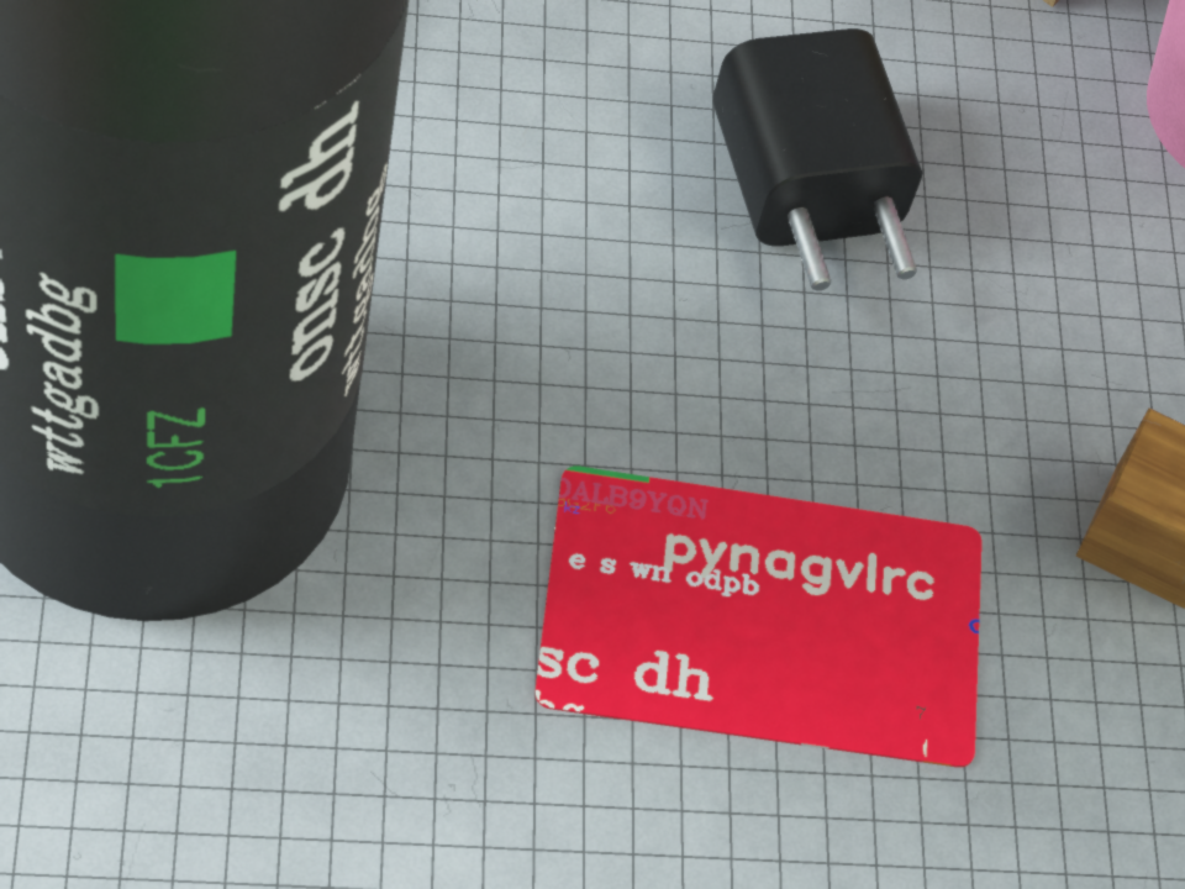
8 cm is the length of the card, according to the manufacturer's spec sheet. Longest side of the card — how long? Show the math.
Actual size: about 8.0 cm (your figure)
So the length is 8.0 cm.
